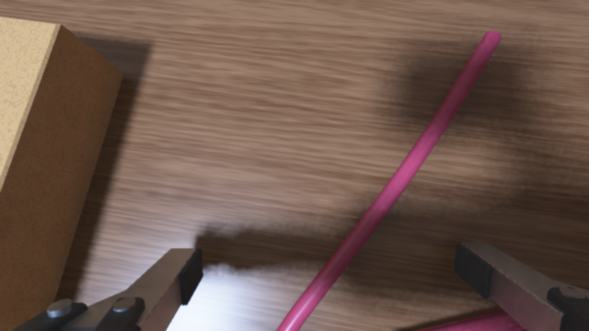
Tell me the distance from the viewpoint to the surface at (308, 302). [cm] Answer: 10
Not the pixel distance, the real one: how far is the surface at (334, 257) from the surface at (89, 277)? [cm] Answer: 9.9
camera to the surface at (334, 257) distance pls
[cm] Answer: 10.3
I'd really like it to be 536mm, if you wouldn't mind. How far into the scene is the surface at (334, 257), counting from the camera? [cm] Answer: 10.3
